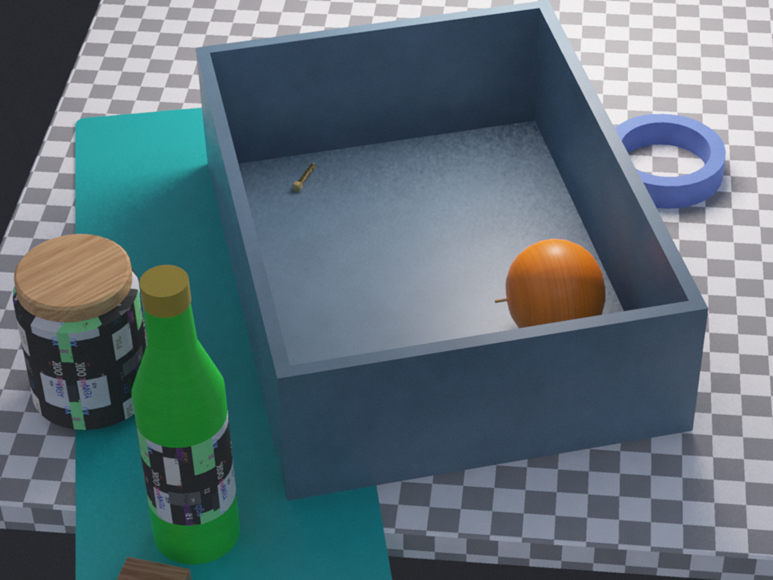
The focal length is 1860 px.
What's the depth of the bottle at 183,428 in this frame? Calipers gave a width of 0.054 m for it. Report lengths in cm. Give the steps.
Real size = 5.4 cm (from the question)
Edge pixels: (135, 421), (227, 408)
Size in pixels = √((227 − 135)² + (421 − 408)²) = 93 px
Depth = focal length × real size ÷ size in pixels = 1860 × 5.4 ÷ 93 = 108.0 cm
